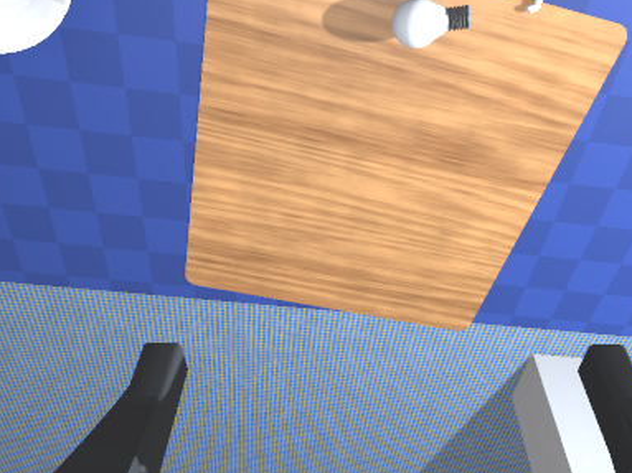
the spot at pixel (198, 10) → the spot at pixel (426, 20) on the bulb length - 16.7 centimeters
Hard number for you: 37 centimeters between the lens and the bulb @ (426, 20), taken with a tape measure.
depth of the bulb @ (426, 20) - 37 centimeters
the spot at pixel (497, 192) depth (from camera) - 49 centimeters
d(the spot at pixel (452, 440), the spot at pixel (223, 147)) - 221.9 centimeters
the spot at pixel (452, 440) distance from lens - 235.4 centimeters
